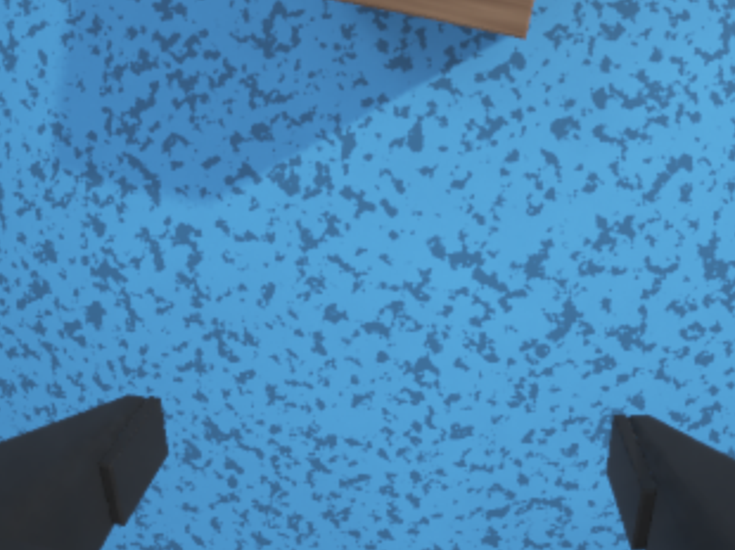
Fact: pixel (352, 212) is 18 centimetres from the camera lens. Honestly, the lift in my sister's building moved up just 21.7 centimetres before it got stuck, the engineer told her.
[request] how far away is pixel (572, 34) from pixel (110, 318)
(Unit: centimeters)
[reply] 13.9 centimetres.
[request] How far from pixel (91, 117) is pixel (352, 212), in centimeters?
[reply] 7 centimetres.
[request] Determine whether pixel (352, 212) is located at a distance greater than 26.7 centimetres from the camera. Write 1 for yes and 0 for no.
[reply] 0
